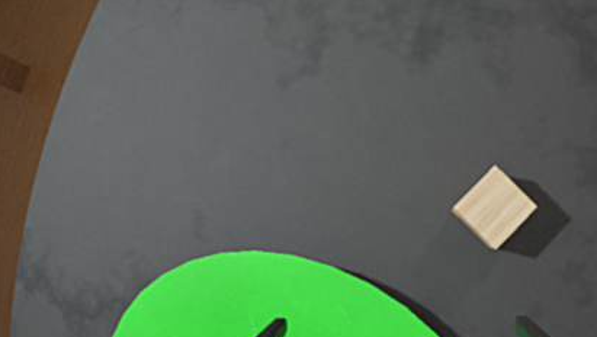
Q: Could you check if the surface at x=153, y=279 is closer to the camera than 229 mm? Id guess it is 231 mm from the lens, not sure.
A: No
